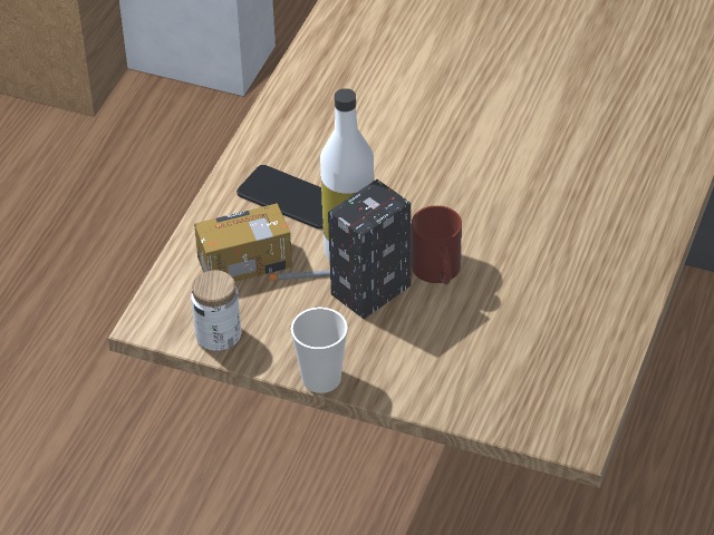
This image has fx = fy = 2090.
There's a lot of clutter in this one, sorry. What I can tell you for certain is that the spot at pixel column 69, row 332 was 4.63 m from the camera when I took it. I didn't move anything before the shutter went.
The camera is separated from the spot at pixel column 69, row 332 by 4.63 m.
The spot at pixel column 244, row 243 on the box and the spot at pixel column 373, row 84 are 0.54 m apart.
